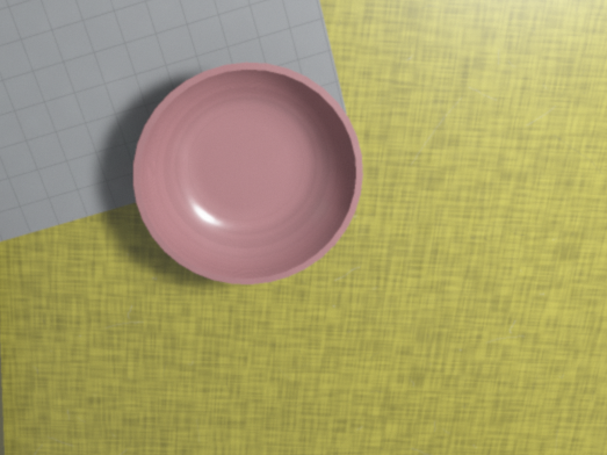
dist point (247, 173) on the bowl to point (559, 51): 15.9 cm.
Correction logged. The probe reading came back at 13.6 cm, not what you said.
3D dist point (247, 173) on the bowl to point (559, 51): 13.6 cm.
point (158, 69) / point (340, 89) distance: 7.4 cm.
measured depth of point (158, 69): 30.4 cm.
